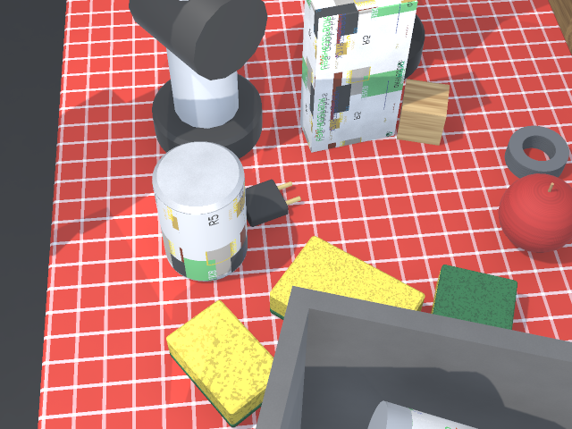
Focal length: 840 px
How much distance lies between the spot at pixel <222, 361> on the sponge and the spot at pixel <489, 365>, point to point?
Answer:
about 247 mm
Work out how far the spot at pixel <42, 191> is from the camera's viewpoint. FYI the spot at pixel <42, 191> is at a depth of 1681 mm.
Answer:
1681 mm
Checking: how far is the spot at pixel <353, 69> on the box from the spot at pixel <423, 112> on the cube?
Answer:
about 96 mm
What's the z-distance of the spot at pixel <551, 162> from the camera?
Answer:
about 800 mm
